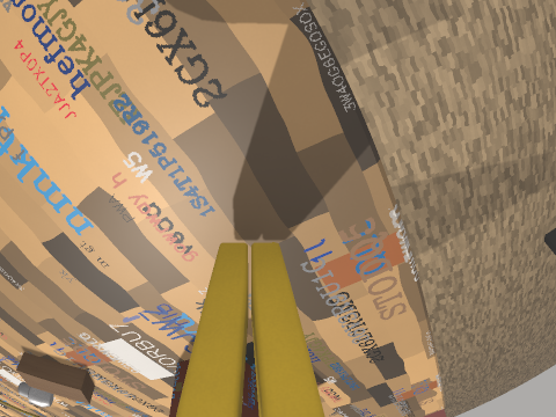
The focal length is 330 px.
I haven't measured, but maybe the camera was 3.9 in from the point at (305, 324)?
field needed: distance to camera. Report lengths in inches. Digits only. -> 6.4
